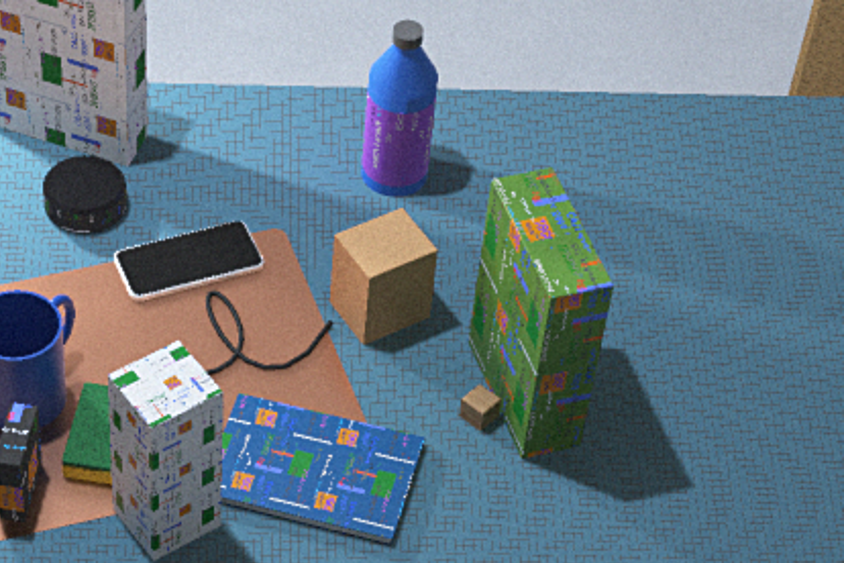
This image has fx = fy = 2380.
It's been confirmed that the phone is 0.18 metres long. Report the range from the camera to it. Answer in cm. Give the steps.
Actual size ≈ 18.0 cm (from the question)
Edge pixels: (123, 277), (253, 244)
Size in pixels = sqrt((253 - 123)^2 + (277 - 244)^2) = 134 px
Depth = focal length * actual size / size in pixels = 2380 * 18.0 / 134 = 319.7 cm
